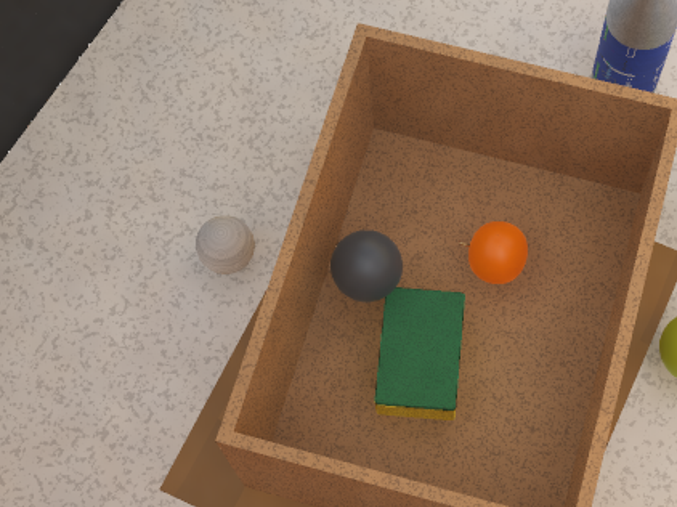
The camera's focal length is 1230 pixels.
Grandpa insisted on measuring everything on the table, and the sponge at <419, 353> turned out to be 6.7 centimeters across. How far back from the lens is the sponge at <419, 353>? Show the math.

Actual size ≈ 6.7 cm (given)
Edges: (380, 350), (458, 356)
Apparent size = √((458 - 380)² + (356 - 350)²) = 78 px
Depth = focal length × actual size / apparent size = 1230 × 6.7 / 78 = 105.7 cm
